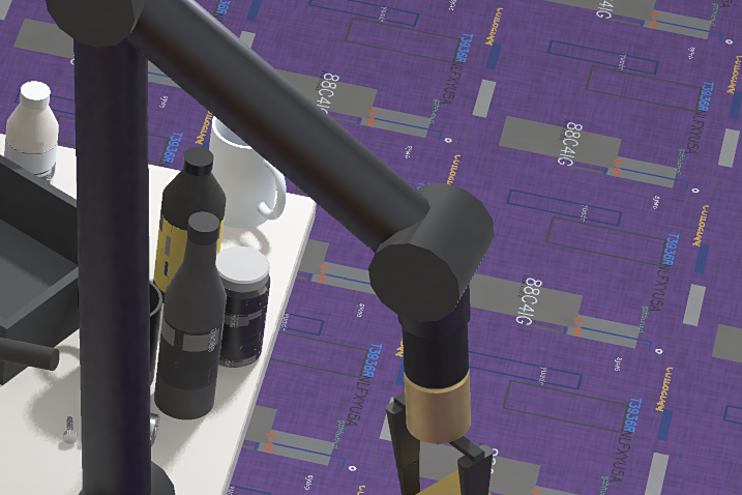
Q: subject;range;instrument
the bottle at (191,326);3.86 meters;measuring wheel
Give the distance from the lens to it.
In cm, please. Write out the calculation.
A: Distance from the camera ≈ 386.0 cm (from the question)
No estimate is needed, so the answer is 386.0 cm.
